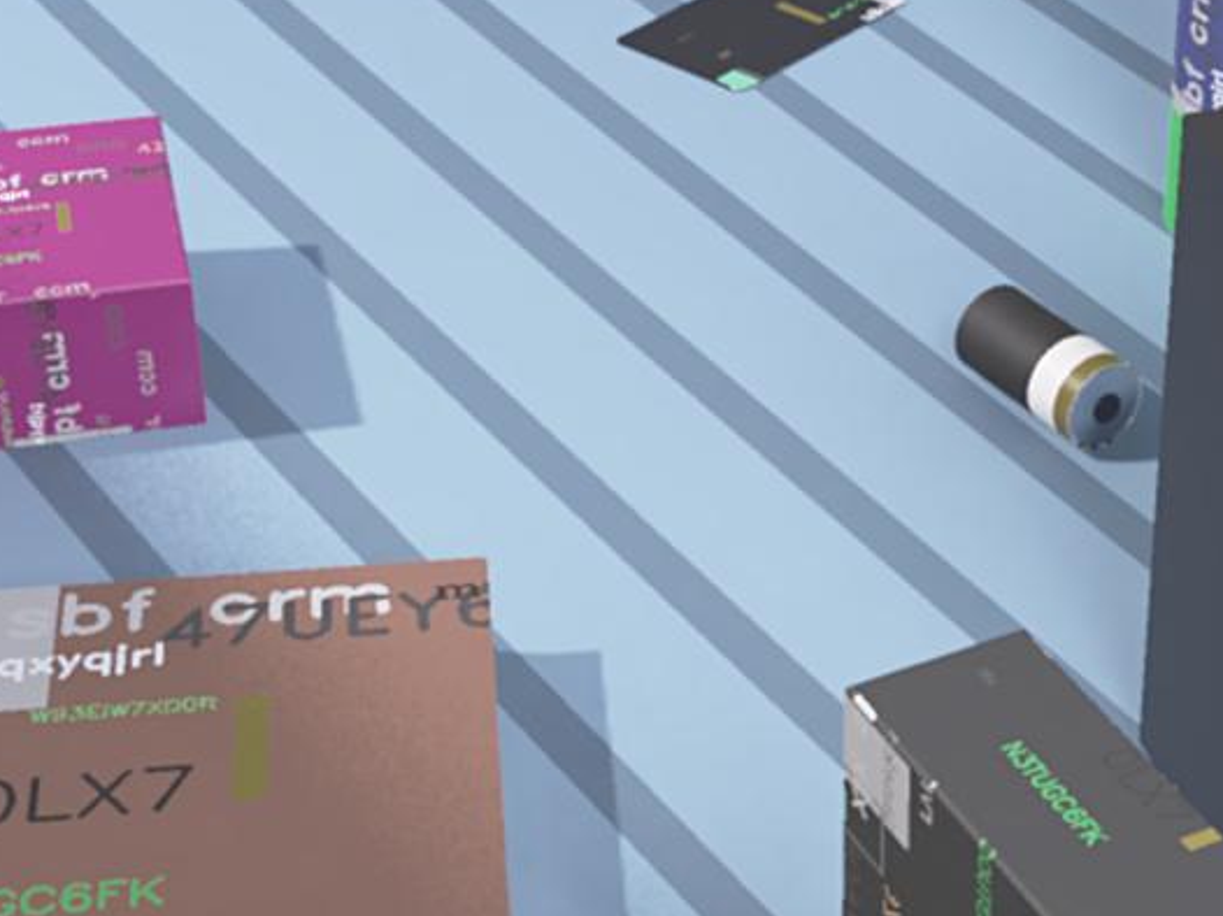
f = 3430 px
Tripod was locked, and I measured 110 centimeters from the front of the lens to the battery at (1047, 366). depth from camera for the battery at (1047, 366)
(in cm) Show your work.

Depth = 110.0 cm (your figure)
No estimate is needed, so the answer is 110.0 cm.
